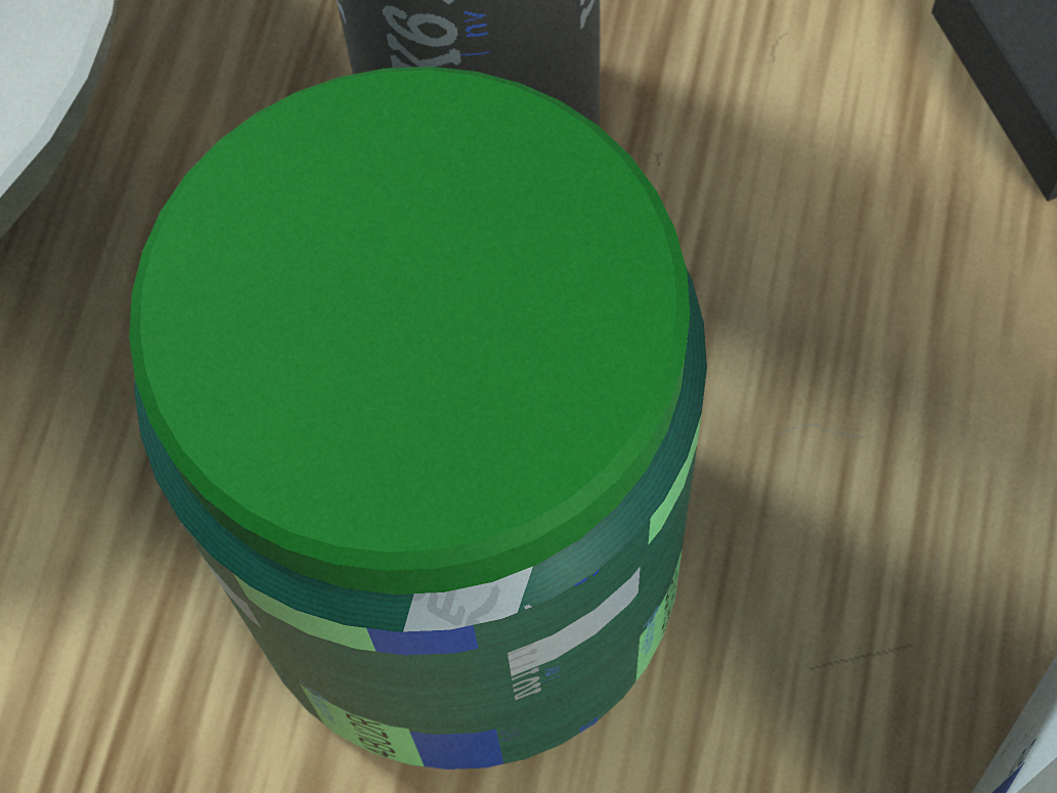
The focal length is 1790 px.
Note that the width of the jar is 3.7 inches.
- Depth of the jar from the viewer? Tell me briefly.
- 11.2 inches.
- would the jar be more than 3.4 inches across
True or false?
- True
